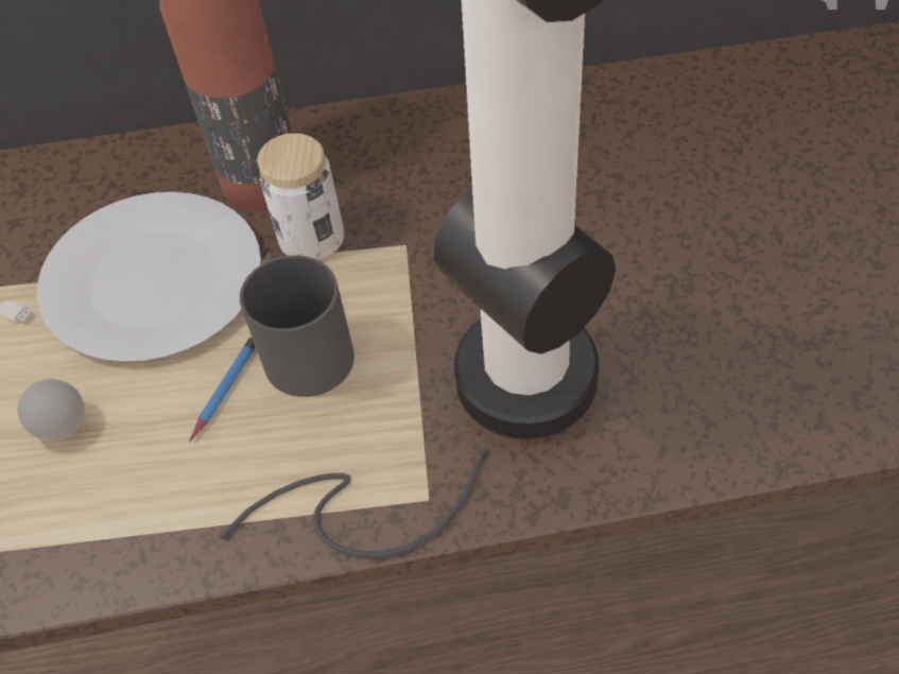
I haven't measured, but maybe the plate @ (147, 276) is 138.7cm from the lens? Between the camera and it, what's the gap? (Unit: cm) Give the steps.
Actual size ≈ 22.1 cm
Opposite edges: (40, 312), (255, 240)
Size in the image = √((255 - 40)² + (312 - 240)²) = 227 px
Focal length ≈ 1100 px
Distance from the camera = focal length × actual size / size in the image = 1100 × 22.1 / 227 = 107.1 cm
